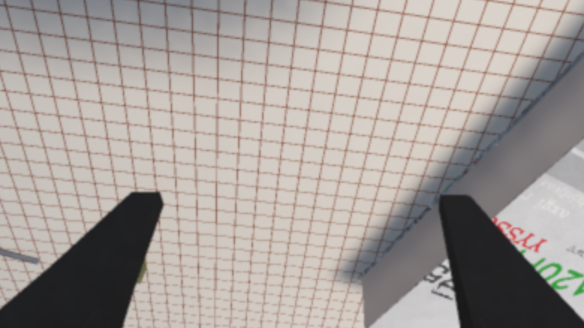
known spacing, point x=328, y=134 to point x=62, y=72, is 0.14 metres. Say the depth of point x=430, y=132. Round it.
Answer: The camera is 0.26 metres from point x=430, y=132.
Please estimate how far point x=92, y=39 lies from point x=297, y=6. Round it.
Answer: It comes to 0.1 metres.
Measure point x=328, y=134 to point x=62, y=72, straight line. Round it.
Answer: 0.14 metres
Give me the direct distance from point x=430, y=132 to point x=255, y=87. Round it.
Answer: I get 0.1 metres.
